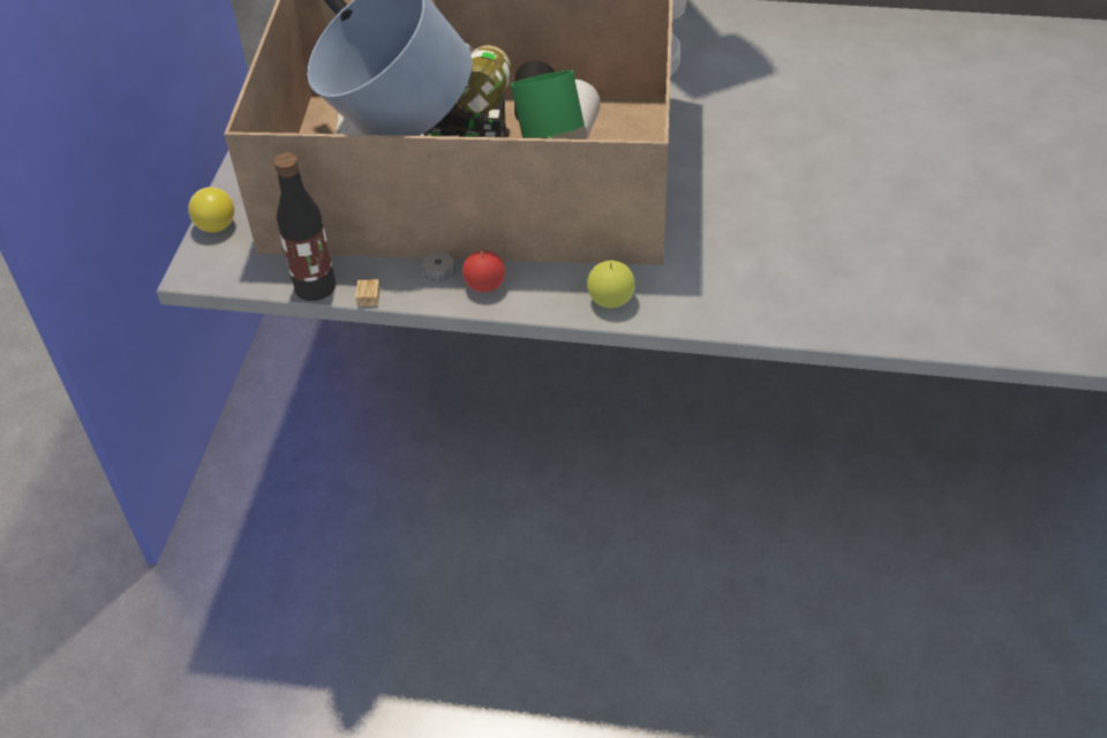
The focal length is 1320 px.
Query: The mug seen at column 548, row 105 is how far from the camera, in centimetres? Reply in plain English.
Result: Seen from the camera, the mug seen at column 548, row 105 lies at a depth of 181 cm.
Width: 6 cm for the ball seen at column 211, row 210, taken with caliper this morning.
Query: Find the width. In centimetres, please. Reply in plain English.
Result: The ball seen at column 211, row 210 has a width of 6 cm.
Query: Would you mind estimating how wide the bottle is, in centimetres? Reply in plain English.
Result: Measured across, the bottle comes to 5 cm.
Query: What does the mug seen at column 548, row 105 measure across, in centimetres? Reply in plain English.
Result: The mug seen at column 548, row 105 measures 8 cm across.
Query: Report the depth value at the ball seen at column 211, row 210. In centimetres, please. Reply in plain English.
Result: The camera sees the ball seen at column 211, row 210 at a depth of 185 cm.
